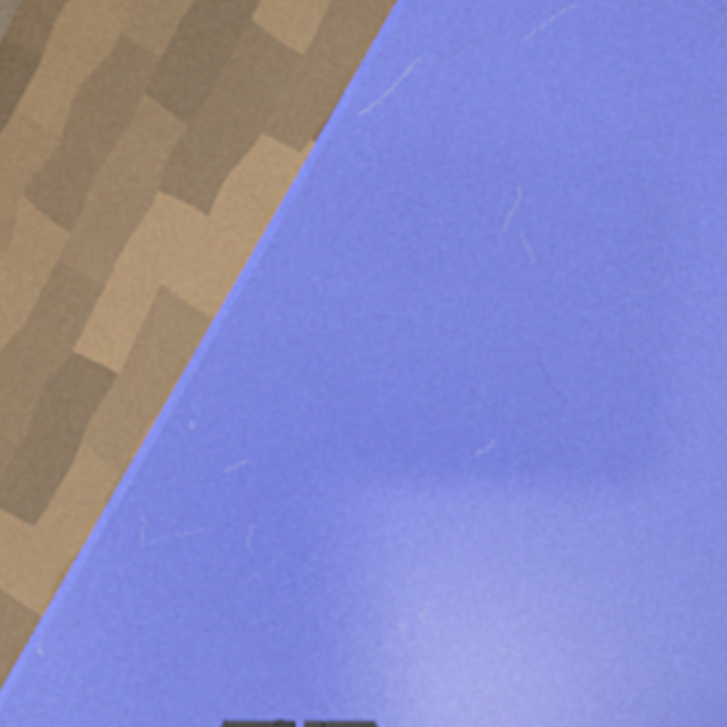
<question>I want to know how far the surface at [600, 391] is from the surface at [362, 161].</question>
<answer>around 65 millimeters</answer>
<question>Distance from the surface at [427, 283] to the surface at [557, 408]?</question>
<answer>around 36 millimeters</answer>
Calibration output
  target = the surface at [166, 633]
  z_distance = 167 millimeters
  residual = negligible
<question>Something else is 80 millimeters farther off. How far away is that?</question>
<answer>247 millimeters</answer>
